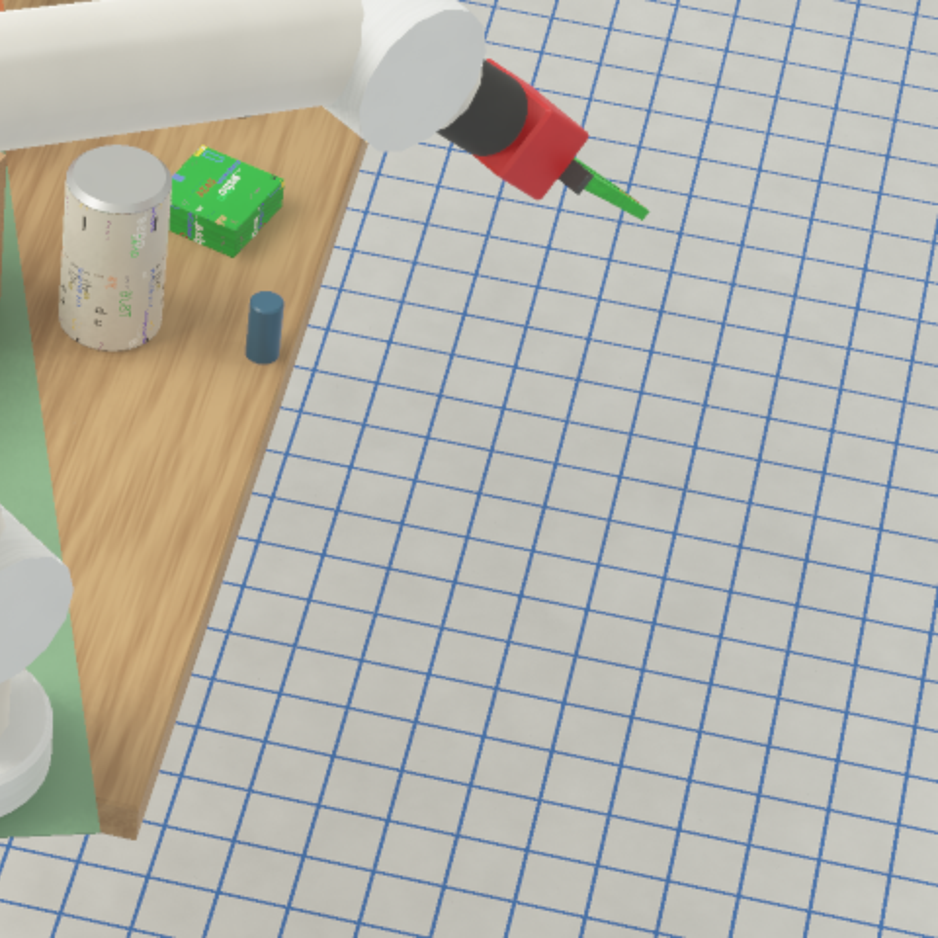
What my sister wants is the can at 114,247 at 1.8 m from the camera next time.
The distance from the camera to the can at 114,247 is 2.92 m.
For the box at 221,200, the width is 0.07 m.
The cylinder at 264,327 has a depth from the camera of 2.96 m.
